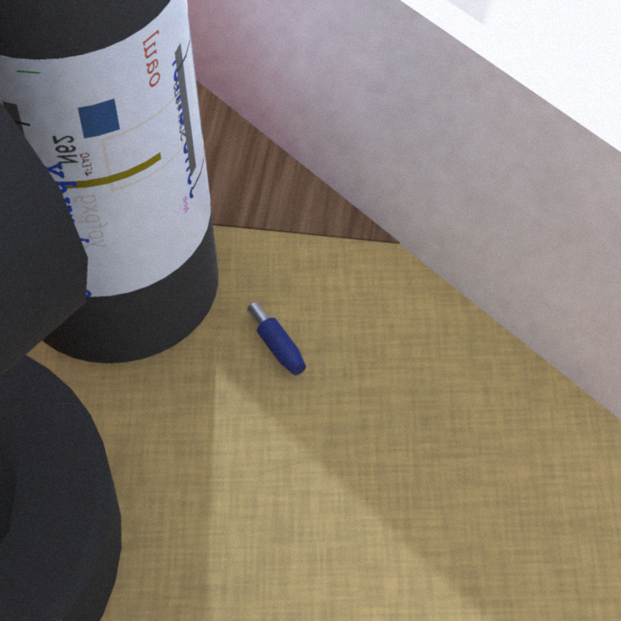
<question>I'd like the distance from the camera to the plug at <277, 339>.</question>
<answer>roughly 53.3 centimetres</answer>
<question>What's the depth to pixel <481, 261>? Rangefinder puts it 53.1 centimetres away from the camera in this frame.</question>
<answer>53.1 centimetres</answer>
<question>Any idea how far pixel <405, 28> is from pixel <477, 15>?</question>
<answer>roughly 17 centimetres</answer>
